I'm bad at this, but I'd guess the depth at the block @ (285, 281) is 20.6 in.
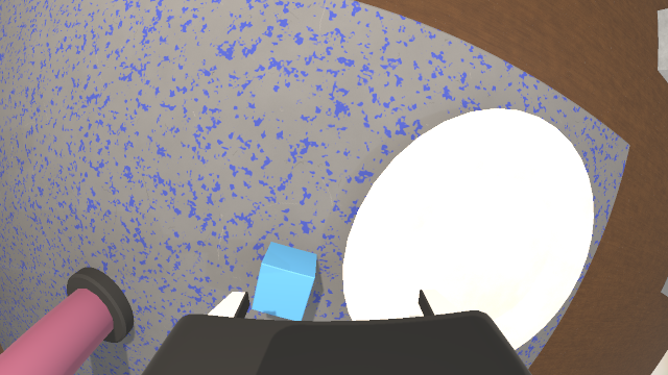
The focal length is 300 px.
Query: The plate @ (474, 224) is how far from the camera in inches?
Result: The scene depth at the plate @ (474, 224) is 9 in.
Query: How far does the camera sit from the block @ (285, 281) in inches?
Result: The distance between the lens and the block @ (285, 281) is 7.8 in.
